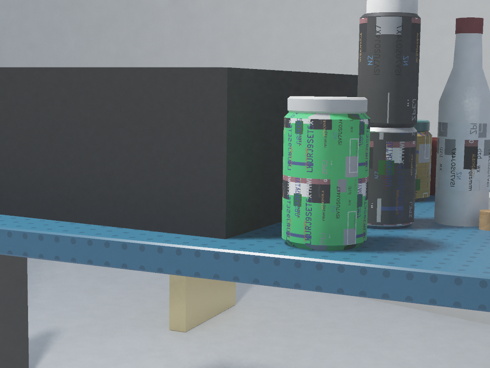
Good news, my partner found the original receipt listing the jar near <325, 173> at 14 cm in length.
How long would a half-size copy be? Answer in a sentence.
That would be 7 cm.
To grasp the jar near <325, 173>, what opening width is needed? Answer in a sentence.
The width of the jar near <325, 173> is 7.9 cm.
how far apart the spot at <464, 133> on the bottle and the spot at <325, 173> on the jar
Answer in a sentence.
The direct distance between the spot at <464, 133> on the bottle and the spot at <325, 173> on the jar works out to 22.8 cm.
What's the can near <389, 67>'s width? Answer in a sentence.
The can near <389, 67> measures 6.3 cm across.
